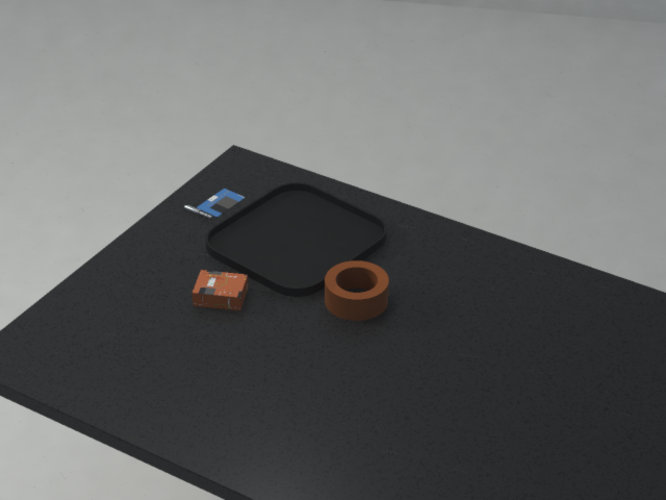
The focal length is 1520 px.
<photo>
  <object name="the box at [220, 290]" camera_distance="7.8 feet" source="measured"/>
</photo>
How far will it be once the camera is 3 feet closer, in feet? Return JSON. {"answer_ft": 4.8}
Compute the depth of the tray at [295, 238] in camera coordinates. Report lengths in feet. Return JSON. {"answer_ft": 8.3}
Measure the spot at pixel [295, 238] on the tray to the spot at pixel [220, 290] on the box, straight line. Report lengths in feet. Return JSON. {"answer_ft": 0.7}
